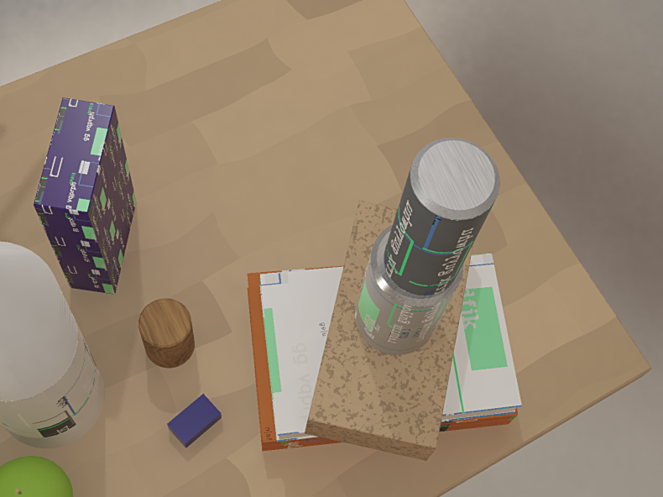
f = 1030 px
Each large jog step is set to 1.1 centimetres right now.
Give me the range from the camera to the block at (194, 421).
86.7 centimetres.

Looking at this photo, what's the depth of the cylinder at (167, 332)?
84.6 centimetres.

